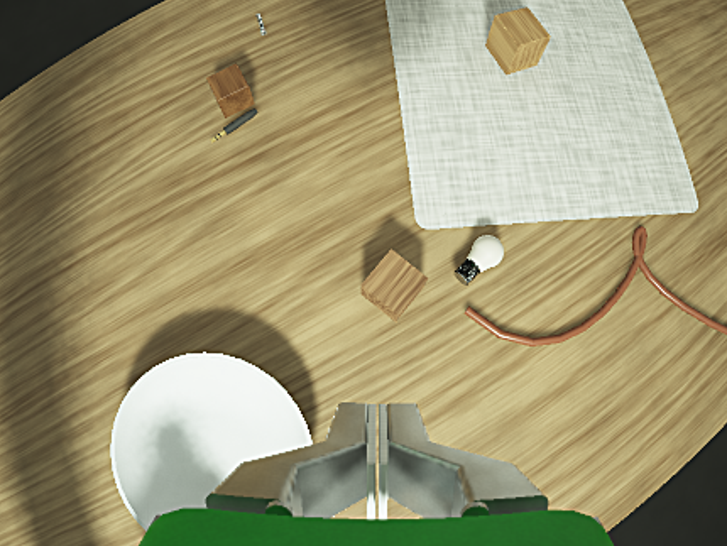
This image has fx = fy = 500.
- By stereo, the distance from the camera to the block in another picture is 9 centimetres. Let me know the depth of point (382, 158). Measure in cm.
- 37.6 centimetres.
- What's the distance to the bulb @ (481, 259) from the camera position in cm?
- 33.6 centimetres.
